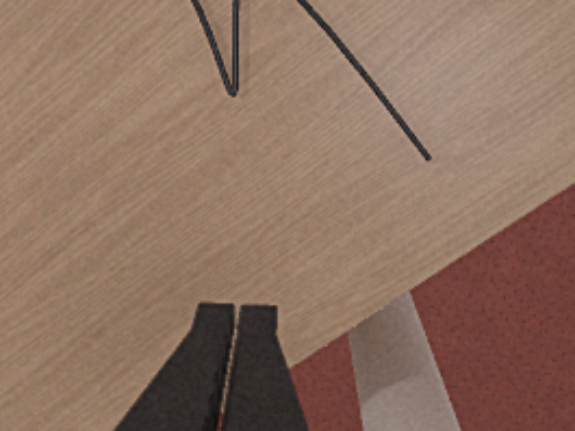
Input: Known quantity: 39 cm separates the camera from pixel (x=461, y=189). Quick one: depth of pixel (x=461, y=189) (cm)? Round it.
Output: 39 cm
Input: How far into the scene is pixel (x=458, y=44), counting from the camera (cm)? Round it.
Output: 34 cm
